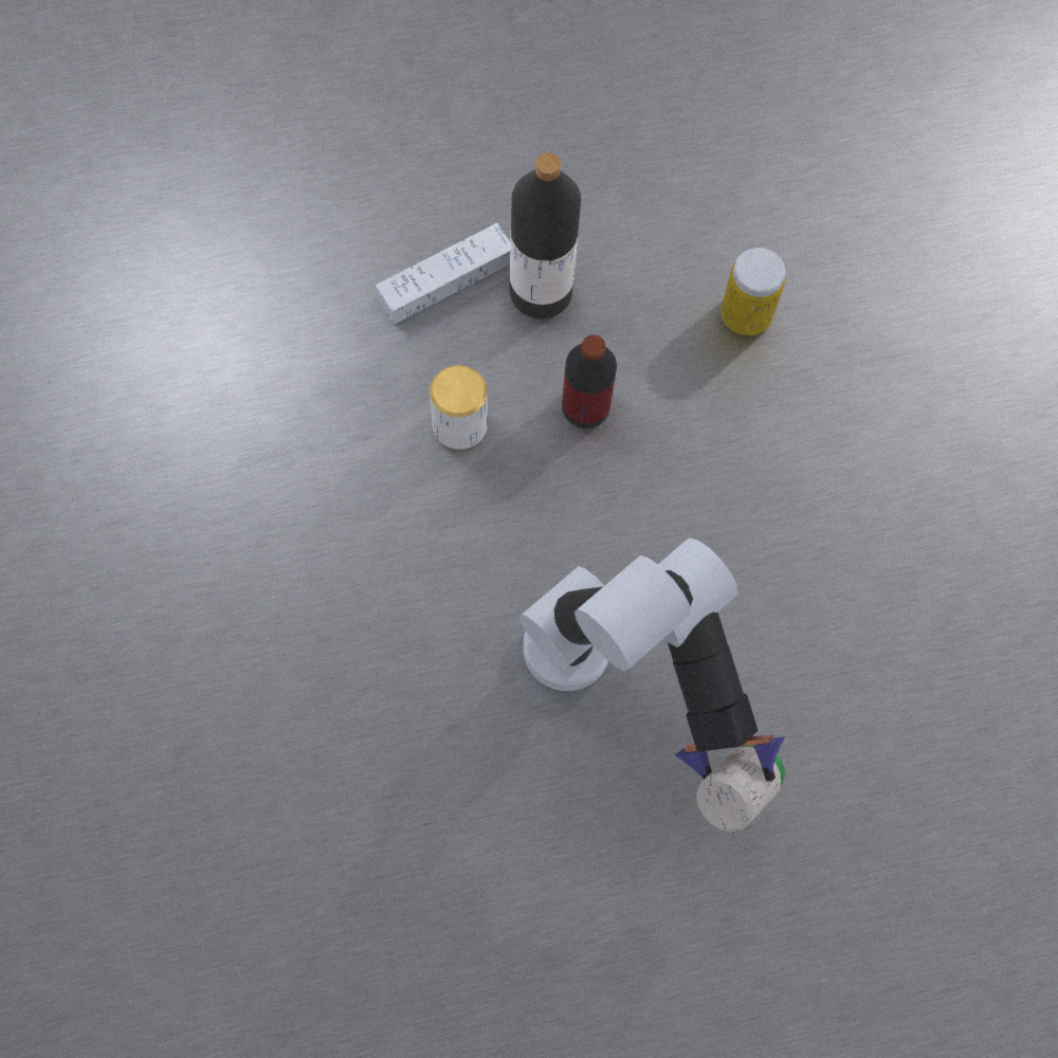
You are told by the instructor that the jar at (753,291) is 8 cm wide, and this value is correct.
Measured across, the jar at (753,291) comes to 8 cm.
